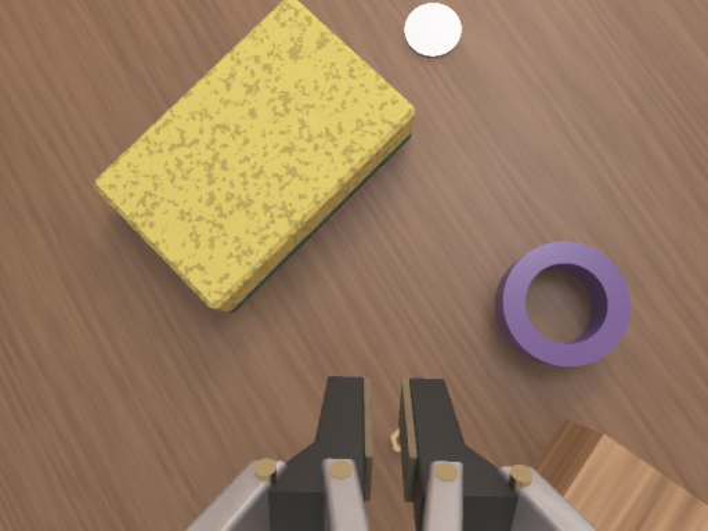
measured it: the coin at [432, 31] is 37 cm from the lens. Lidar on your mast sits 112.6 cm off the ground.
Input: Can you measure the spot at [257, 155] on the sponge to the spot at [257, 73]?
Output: about 4.6 cm
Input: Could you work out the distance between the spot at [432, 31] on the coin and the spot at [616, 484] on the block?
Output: about 26.6 cm
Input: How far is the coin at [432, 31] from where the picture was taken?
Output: 37 cm
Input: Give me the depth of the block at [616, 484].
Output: about 27.3 cm
